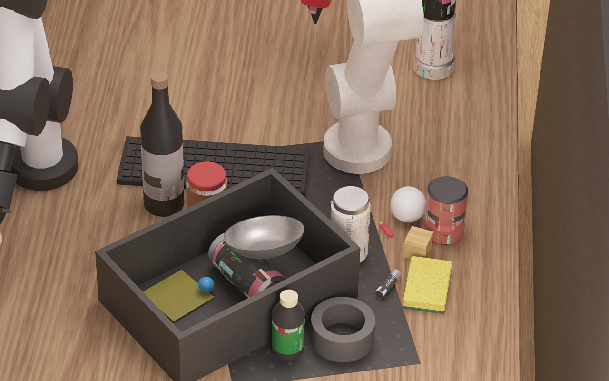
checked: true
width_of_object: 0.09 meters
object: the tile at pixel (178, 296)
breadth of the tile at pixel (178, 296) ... 0.09 meters
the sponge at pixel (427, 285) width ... 0.08 meters
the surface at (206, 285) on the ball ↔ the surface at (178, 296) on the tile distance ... 0.06 meters
